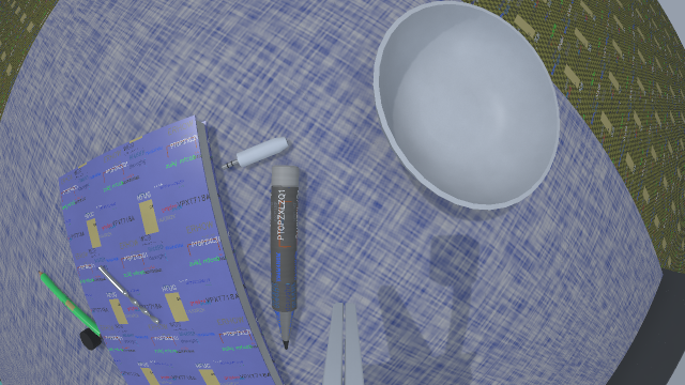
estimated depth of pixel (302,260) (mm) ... 186
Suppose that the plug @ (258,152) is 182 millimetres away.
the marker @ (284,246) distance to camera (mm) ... 177
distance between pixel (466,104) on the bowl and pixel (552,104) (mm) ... 72
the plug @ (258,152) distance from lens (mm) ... 182
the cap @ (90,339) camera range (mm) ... 171
